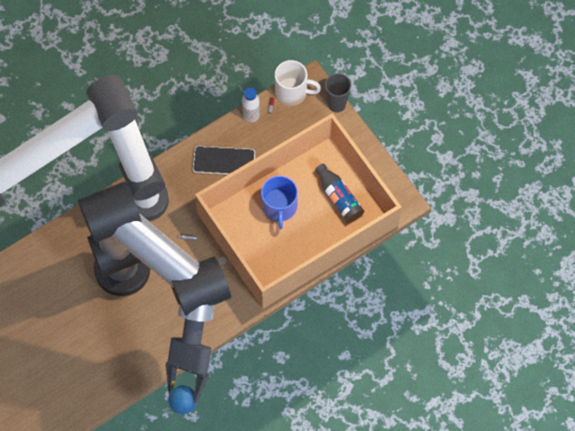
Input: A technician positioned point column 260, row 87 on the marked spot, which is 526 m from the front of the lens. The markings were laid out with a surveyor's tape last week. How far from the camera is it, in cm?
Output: I think there's been a mix-up: it looks like 526 cm, not 526 m.
